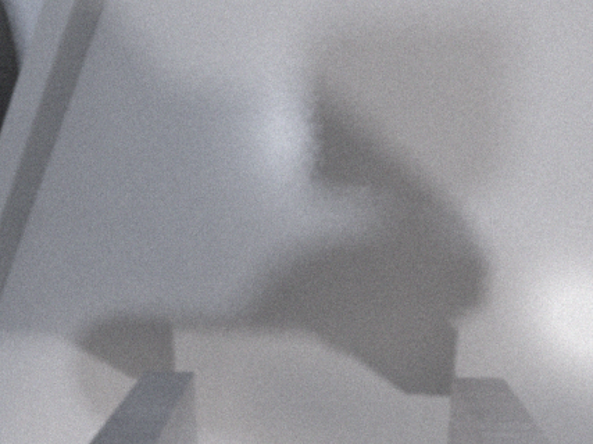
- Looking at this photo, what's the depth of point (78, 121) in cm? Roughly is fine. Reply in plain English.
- Point (78, 121) sits about 10 cm away.
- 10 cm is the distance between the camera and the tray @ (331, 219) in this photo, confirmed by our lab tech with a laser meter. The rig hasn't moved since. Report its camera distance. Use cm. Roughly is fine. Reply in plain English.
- It's 10 cm, as stated.
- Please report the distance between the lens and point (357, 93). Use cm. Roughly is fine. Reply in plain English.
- The camera is 9 cm from point (357, 93).
